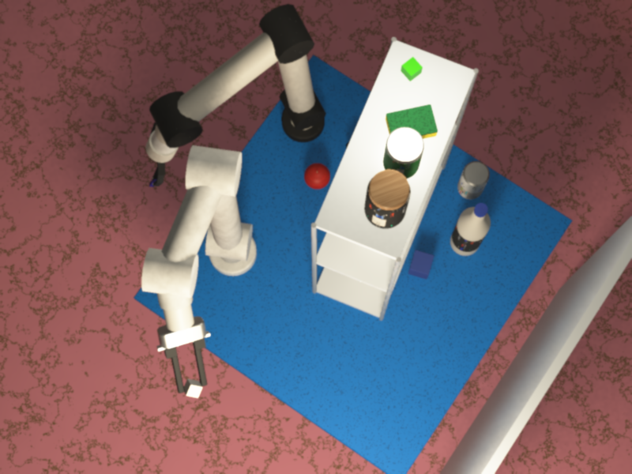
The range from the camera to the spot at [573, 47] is 3.75 metres.
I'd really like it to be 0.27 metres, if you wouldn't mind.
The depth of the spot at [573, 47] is 3.75 metres.
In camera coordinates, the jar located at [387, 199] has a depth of 2.16 metres.
